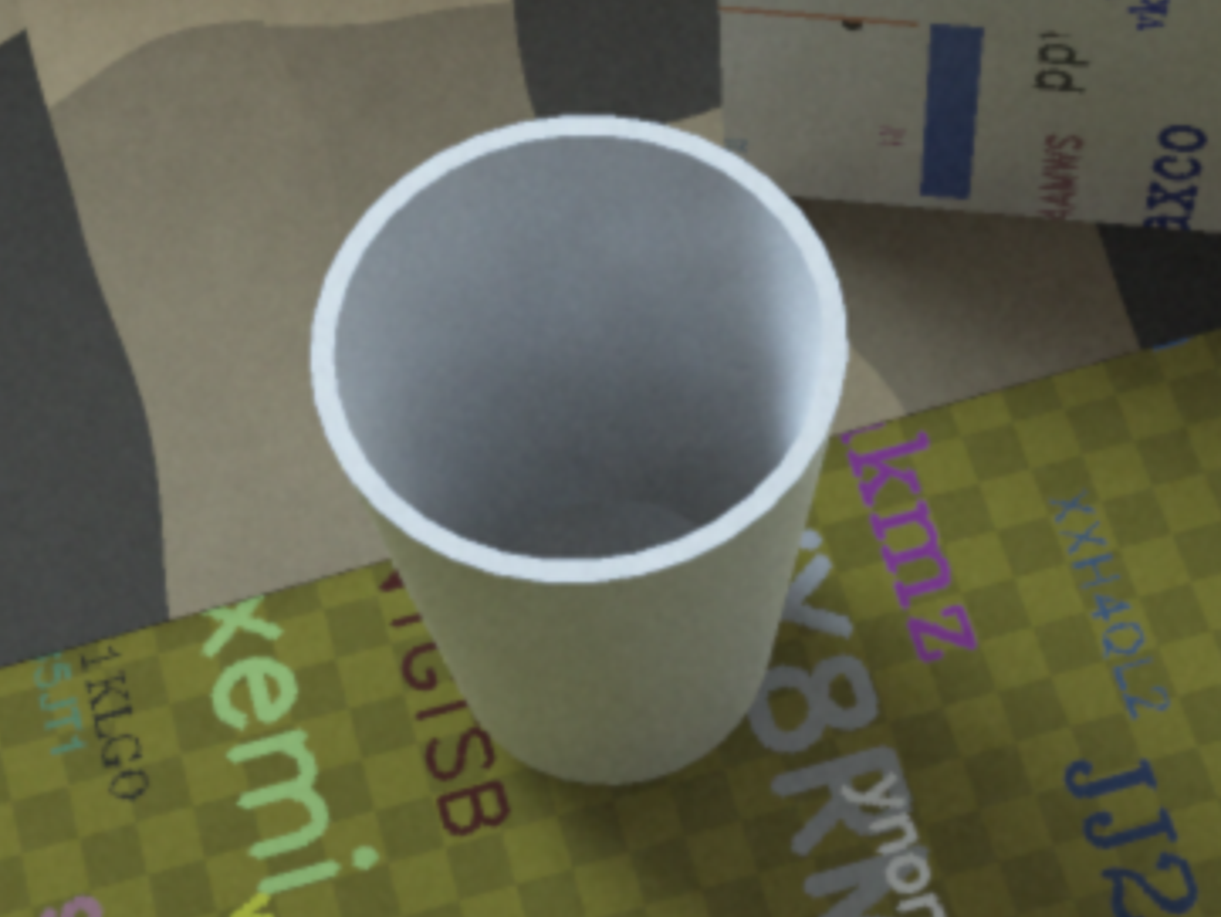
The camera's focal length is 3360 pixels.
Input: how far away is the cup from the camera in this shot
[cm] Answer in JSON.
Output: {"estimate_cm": 52}
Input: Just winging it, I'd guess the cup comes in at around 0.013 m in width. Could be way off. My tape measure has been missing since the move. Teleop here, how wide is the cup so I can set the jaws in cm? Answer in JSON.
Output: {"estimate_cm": 6.8}
